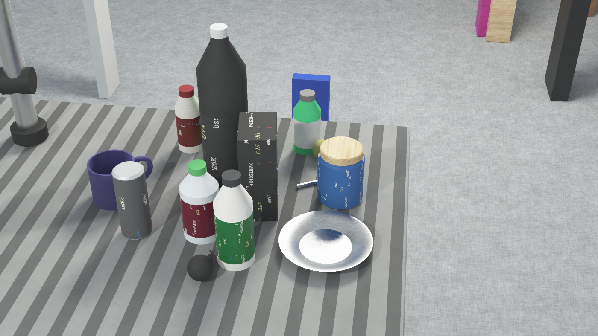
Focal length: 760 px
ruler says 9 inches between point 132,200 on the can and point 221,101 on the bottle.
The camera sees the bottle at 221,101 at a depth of 52.2 inches.
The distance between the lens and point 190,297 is 47.2 inches.
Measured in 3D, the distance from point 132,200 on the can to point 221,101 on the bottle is 9 inches.
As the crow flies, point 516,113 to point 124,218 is 83.4 inches.
